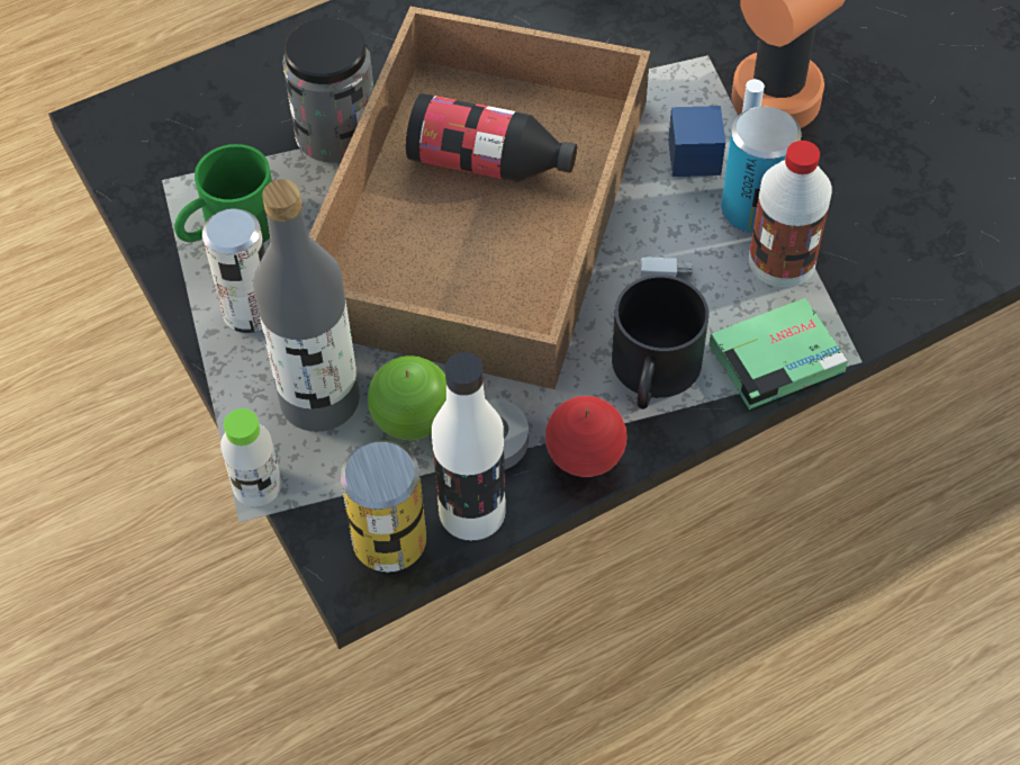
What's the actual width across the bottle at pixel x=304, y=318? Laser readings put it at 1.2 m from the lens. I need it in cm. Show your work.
Distance from the camera ~ 120.0 cm (as stated)
Endpoints: (260, 314), (345, 295)
Size in pixels = sqrt((345 - 260)**2 + (314 - 295)**2) = 87 px
Focal length ~ 1690 px
Real size = distance from the camera * size in pixels / focal length = 120.0 * 87 / 1690 = 6.2 cm
